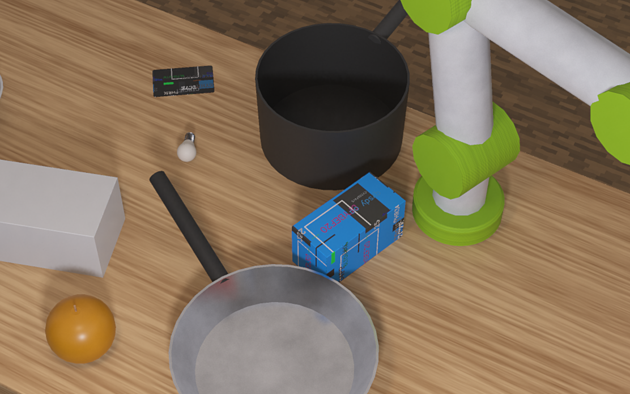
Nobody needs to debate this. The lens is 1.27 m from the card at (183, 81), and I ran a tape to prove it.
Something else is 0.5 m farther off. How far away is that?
1.77 m
